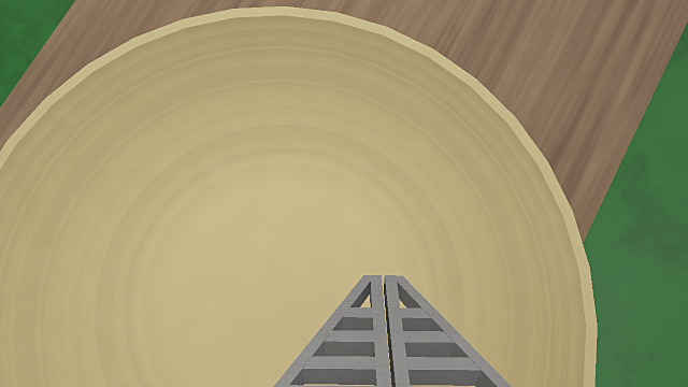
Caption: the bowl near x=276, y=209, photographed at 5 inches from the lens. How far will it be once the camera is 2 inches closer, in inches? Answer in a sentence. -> Going by the figure you gave, it's 3 inches.
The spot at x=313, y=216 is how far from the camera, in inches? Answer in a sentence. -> The depth is 5 inches.
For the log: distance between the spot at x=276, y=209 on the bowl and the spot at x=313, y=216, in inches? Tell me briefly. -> Straight line: 0.4 inches.
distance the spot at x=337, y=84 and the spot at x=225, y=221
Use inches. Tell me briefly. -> Straight line: 2 inches.
